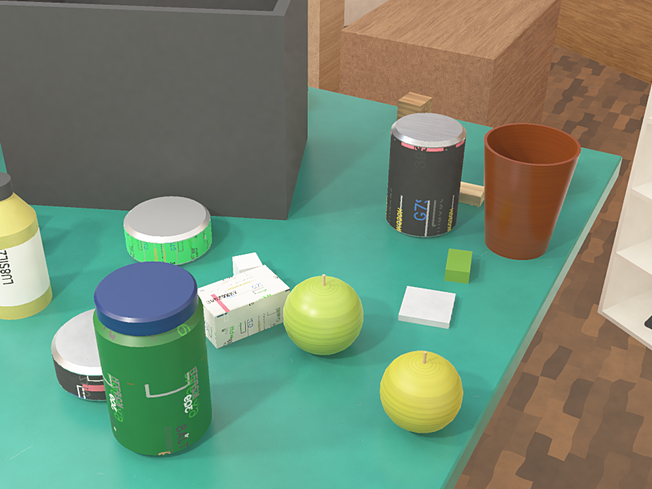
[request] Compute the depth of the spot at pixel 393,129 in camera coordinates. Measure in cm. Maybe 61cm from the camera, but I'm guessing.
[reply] That's 83.6 centimeters.
